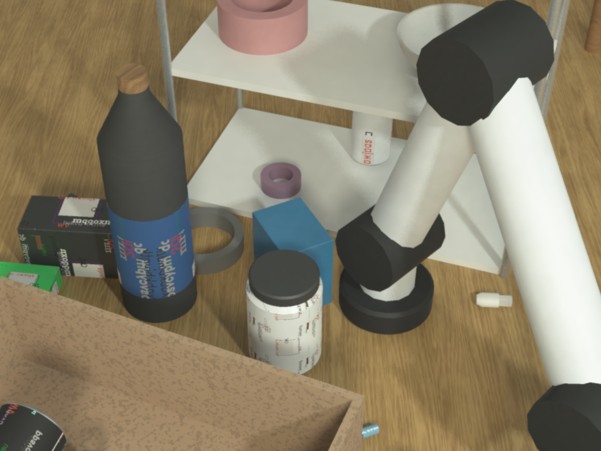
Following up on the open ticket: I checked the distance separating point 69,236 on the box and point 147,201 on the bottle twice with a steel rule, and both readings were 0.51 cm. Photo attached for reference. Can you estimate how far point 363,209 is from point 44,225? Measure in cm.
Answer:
approx. 39.8 cm
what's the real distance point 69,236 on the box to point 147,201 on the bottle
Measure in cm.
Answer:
It looks closer to 17.7 cm, so I'd double-check that 0.51 cm.
